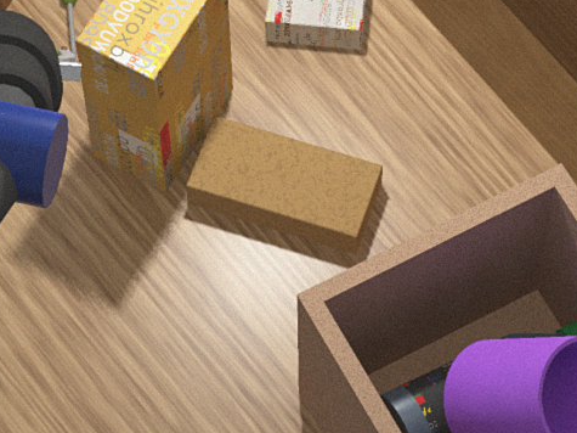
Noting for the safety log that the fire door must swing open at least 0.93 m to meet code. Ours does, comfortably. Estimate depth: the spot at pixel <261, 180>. 2.06 m.
